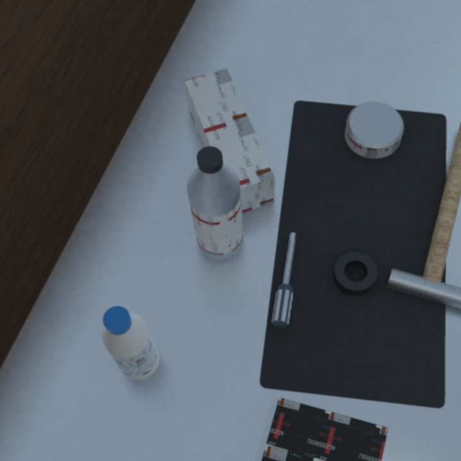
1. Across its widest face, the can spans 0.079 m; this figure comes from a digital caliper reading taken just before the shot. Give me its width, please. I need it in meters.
It's 0.079 m, as stated.
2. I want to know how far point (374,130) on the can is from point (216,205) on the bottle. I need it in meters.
I get 0.299 m.
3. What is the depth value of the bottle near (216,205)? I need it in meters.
0.815 m from the camera.
